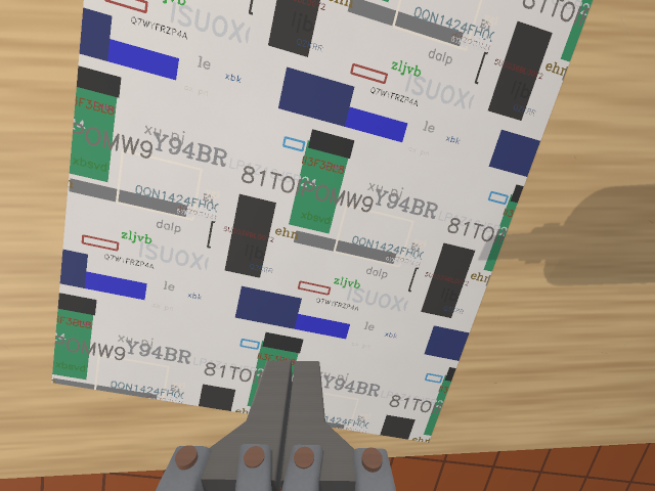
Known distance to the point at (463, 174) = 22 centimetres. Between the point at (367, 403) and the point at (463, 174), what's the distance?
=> 17.9 centimetres
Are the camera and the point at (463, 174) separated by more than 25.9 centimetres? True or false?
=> false
